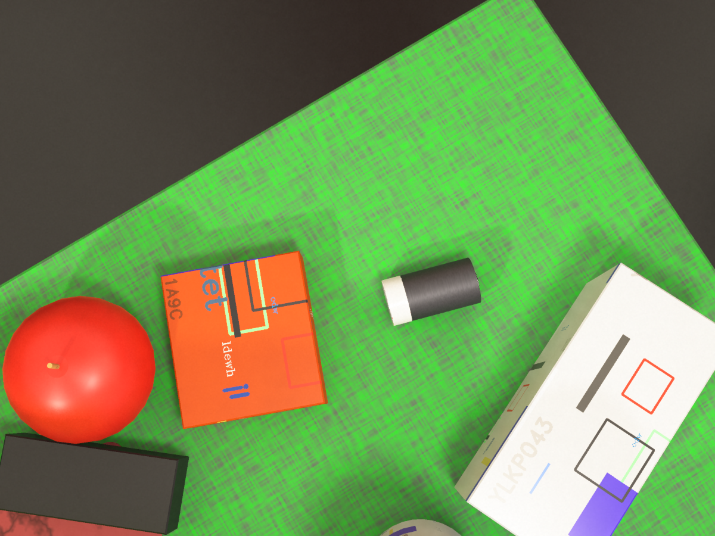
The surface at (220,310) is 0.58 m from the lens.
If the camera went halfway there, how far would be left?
0.29 m
